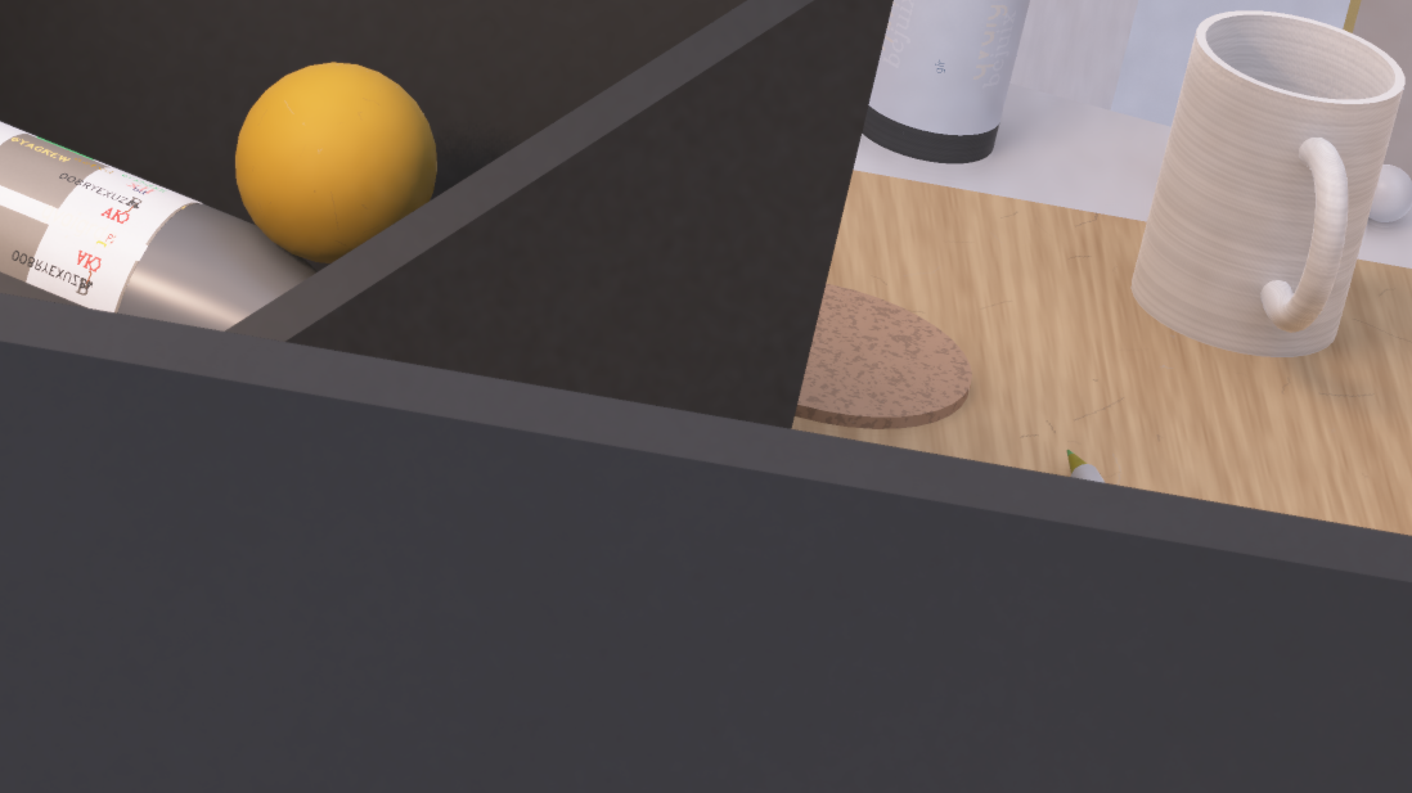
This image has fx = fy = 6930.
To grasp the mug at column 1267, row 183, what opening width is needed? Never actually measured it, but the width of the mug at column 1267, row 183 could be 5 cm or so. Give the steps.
Distance from the camera ~ 215.0 cm
Endpoints: (1164, 156), (1369, 211)
Apparent size = sqrt((1369 - 1164)**2 + (211 - 156)**2) = 212 px
Actual size = distance from the camera * apparent size / focal length = 215.0 * 212 / 6930 = 6.6 cm
